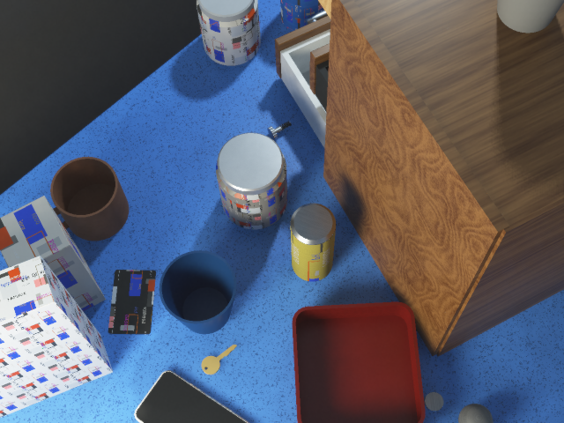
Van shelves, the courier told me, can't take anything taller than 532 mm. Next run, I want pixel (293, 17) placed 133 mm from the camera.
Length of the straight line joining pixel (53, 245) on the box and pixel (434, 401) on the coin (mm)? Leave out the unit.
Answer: 485
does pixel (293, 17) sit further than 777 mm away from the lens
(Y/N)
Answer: Y
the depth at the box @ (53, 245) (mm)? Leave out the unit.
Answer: 942
